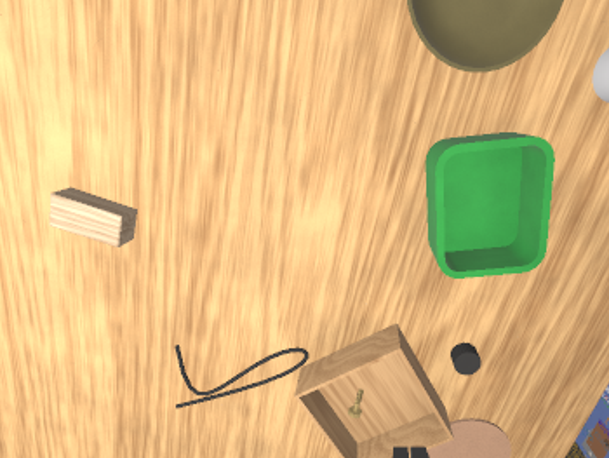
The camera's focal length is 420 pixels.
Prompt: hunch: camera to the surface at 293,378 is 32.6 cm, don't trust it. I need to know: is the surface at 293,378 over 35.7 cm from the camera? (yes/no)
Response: yes

